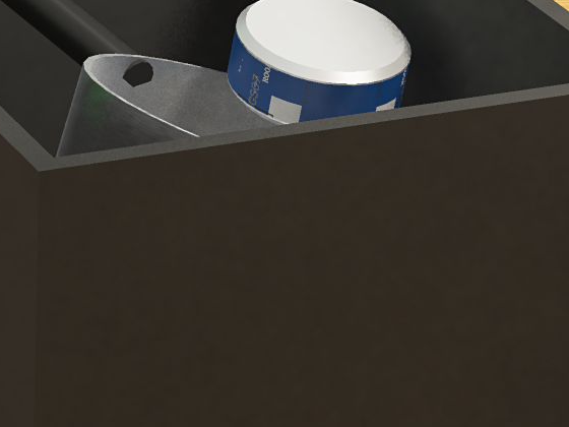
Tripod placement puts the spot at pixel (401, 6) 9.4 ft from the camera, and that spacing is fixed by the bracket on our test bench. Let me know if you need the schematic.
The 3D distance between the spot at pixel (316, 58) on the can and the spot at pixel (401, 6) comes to 0.4 ft.
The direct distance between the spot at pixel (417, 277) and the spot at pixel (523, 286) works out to 0.2 ft.
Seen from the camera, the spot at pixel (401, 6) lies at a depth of 9.4 ft.
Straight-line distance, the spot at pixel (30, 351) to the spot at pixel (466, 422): 0.9 ft.
